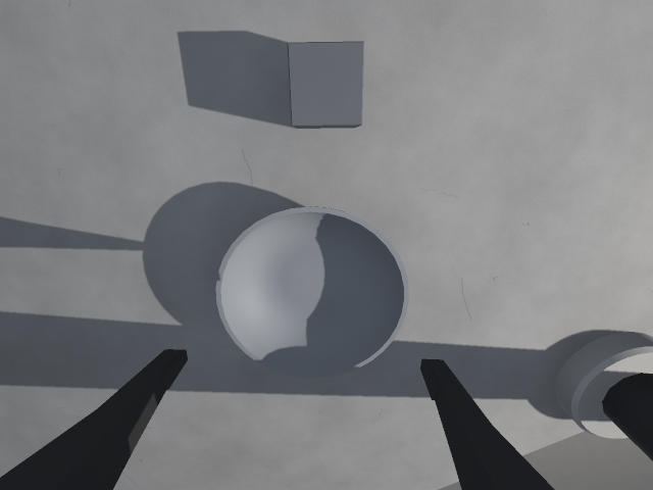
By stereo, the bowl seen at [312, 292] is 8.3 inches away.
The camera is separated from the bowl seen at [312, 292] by 8.3 inches.
